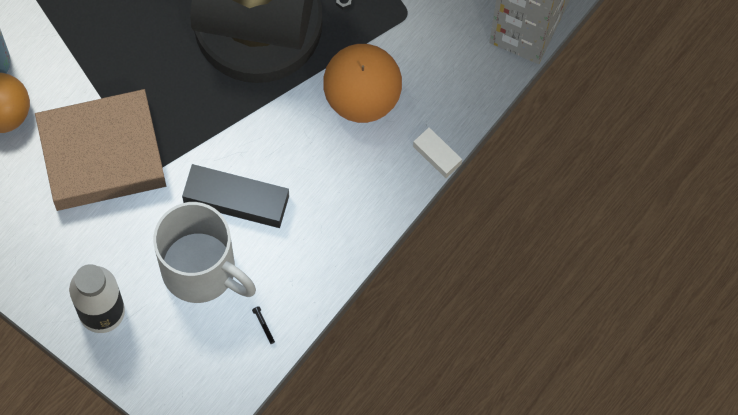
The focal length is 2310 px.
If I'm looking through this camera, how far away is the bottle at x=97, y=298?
Approximately 231 centimeters
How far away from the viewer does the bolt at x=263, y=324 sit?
Approximately 240 centimeters
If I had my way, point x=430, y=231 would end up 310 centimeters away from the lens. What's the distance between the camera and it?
Approximately 338 centimeters
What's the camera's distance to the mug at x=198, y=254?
Approximately 243 centimeters
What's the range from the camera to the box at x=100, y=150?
Approximately 243 centimeters
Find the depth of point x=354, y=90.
Approximately 241 centimeters
